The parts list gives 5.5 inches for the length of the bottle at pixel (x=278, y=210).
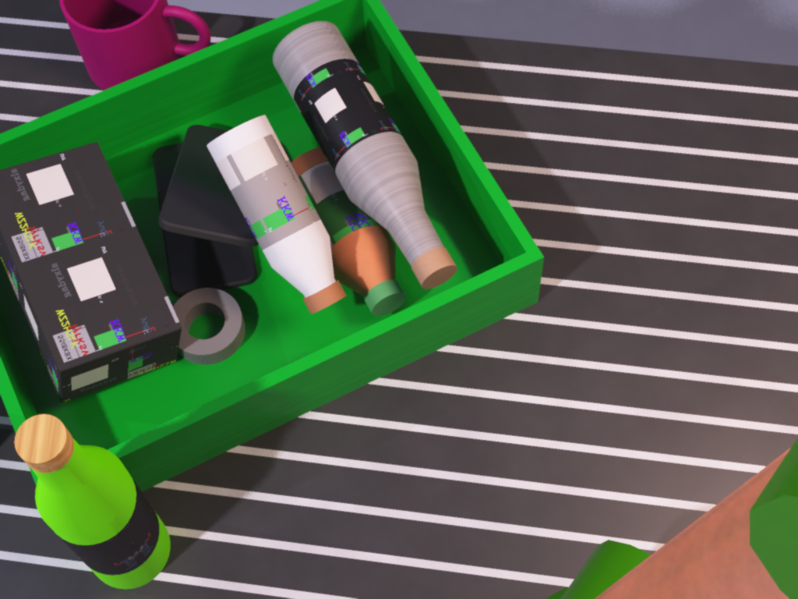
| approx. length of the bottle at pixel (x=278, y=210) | 5.5 inches |
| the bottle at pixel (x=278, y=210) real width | 1.8 inches |
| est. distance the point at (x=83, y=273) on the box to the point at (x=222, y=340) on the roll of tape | 4.4 inches |
